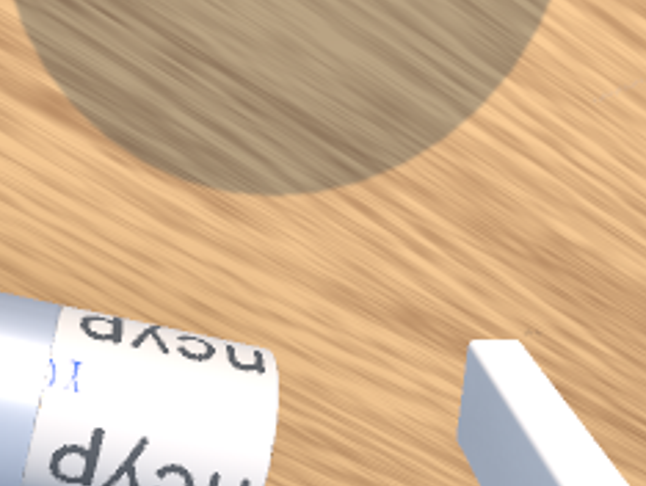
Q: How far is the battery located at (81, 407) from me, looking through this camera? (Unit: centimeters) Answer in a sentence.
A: The camera is separated from the battery located at (81, 407) by 10.6 cm.
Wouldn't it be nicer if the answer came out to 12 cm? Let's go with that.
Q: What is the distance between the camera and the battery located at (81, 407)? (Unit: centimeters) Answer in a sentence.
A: Seen from the camera, the battery located at (81, 407) lies at a depth of 10.6 cm.
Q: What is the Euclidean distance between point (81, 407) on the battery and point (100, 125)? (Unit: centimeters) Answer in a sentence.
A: The vector from point (81, 407) on the battery to point (100, 125) has a length of 3.8 cm.
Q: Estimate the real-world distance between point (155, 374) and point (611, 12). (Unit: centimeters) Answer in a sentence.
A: The vector from point (155, 374) to point (611, 12) has a length of 7.6 cm.
